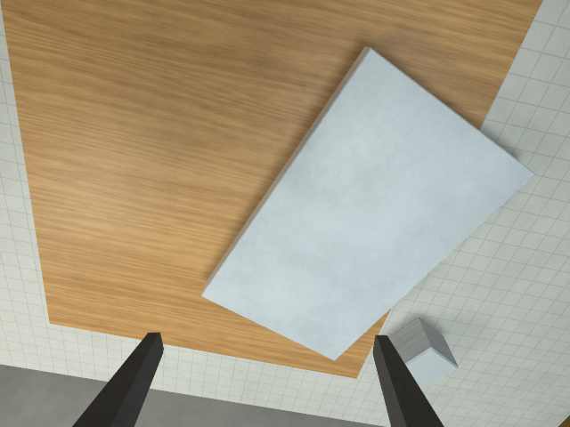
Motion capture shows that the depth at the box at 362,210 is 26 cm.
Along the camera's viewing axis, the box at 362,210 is 26 cm out.
